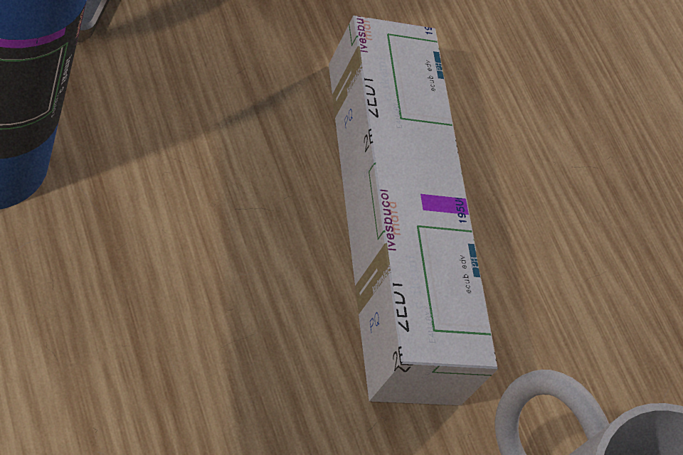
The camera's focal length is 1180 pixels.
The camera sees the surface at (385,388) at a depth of 51 centimeters.
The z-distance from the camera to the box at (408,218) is 53 centimeters.
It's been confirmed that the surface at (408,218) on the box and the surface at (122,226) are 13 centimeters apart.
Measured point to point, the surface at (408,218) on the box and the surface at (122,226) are 13 centimeters apart.
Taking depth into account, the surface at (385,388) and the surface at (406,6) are 25.2 centimeters apart.
